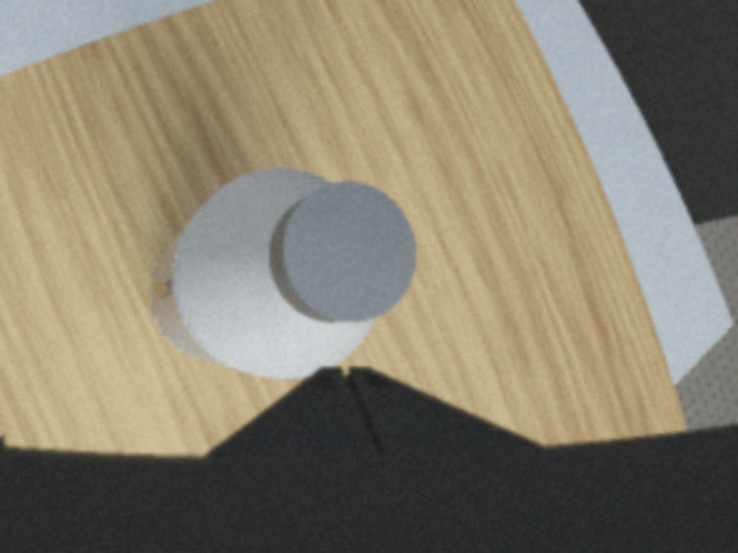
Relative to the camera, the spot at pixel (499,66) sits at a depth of 38.5cm.
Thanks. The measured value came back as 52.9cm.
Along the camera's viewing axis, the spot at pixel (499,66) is 52.9cm out.
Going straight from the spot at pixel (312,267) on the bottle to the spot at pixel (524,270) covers 34.4cm.
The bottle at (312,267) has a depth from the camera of 20.3cm.
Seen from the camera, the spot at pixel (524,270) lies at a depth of 52.1cm.
